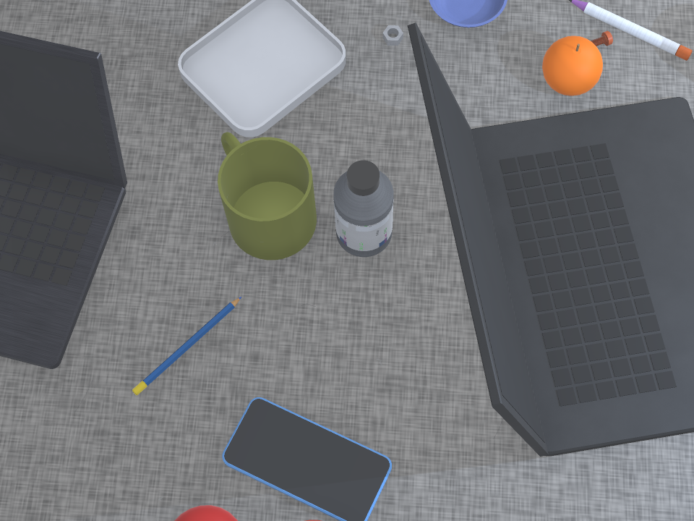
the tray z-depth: 1218 mm
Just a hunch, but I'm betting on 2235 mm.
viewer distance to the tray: 1218 mm
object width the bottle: 55 mm
